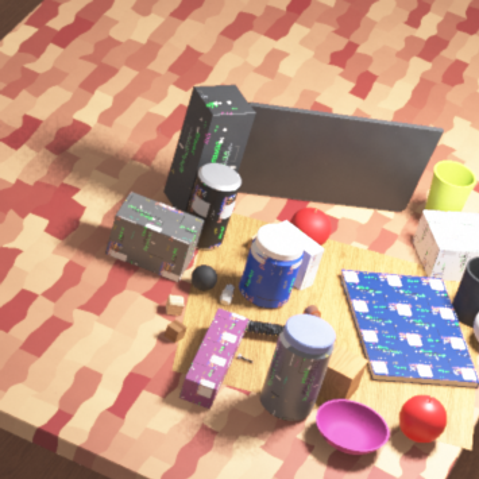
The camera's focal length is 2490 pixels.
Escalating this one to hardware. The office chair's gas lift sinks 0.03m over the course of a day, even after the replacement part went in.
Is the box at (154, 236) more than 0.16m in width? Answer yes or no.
no

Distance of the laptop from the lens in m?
roughly 3.9m

